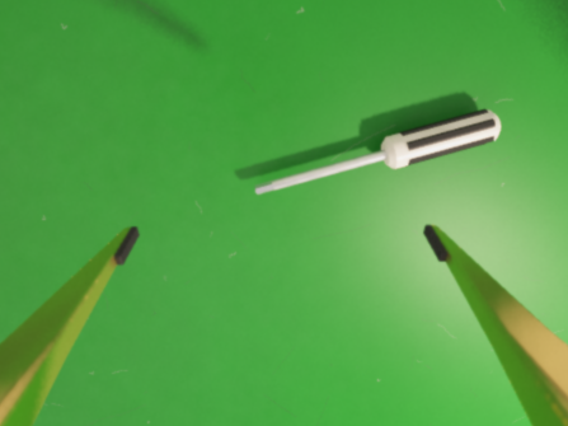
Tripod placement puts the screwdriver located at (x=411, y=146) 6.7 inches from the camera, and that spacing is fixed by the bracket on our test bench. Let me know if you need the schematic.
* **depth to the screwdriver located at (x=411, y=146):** 6.7 inches
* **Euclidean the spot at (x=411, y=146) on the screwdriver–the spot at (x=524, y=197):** 3.6 inches
